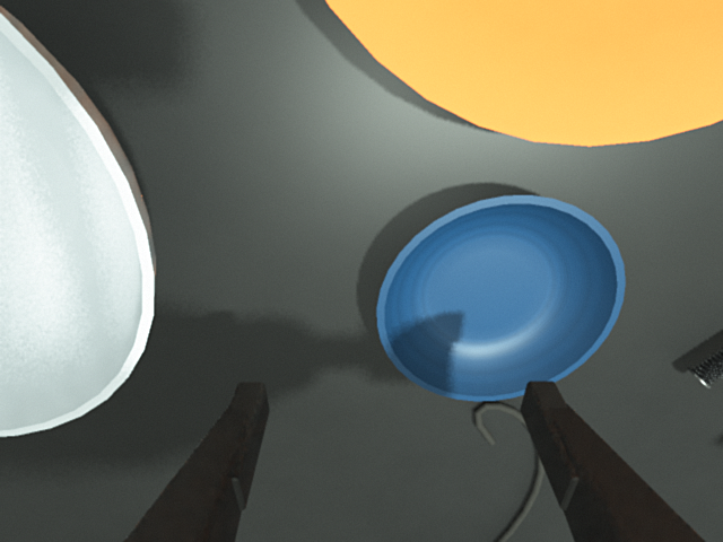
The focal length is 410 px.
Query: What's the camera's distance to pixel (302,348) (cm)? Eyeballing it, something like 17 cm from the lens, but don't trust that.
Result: Roughly 20 cm from the viewpoint.
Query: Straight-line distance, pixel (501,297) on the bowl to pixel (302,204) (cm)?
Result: About 9 cm apart.
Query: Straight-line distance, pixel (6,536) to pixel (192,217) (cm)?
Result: Roughly 28 cm.
